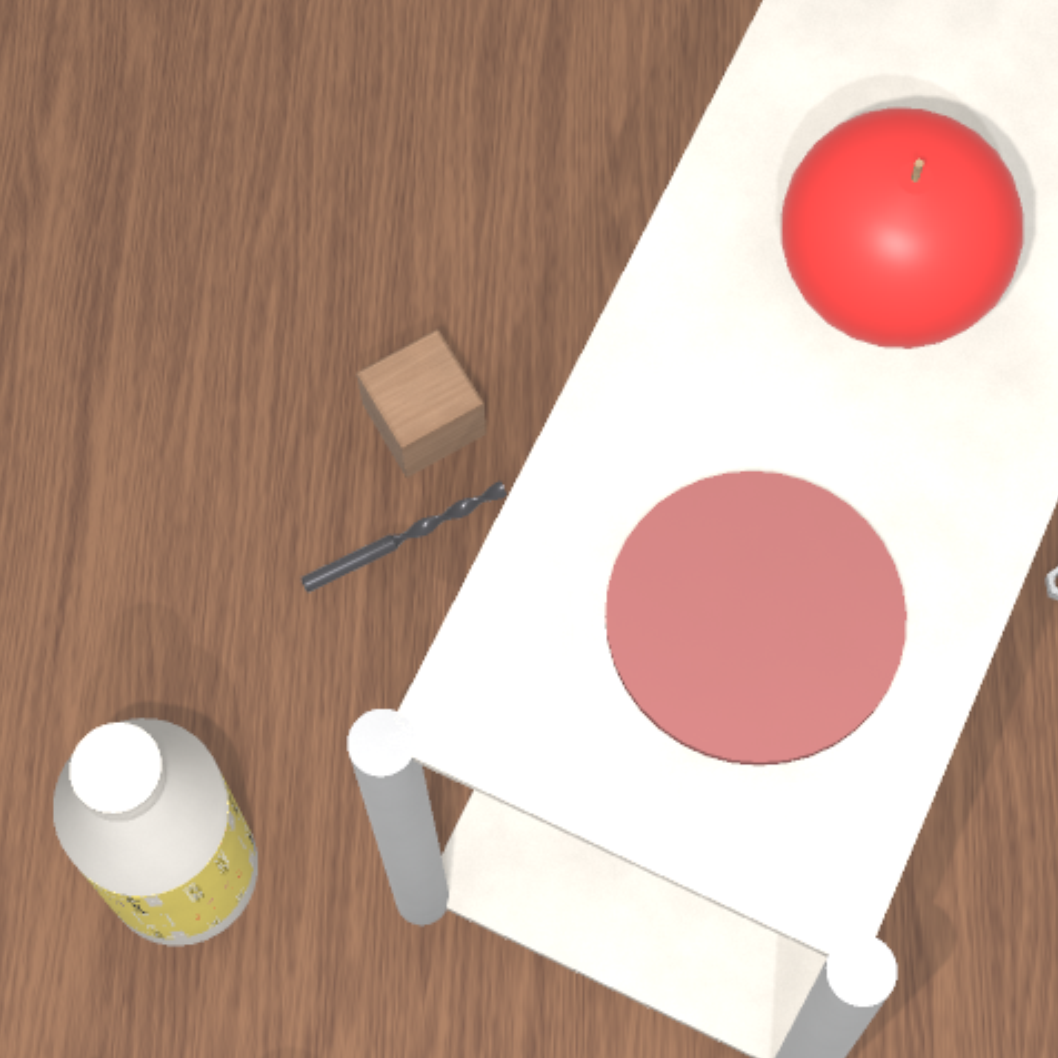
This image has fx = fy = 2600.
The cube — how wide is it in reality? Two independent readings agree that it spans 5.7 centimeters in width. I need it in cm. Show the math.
True size = 5.7 cm (from the question)
There's nothing to calculate: the width is 5.7 cm.
